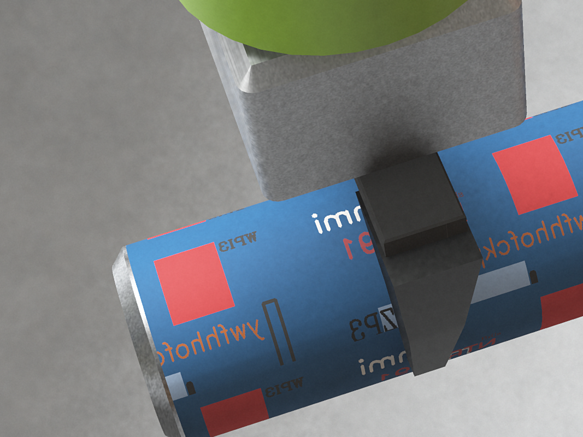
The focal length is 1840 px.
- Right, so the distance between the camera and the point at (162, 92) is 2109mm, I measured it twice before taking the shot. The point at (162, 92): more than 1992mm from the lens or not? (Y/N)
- Y
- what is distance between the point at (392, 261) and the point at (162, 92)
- ~1694mm
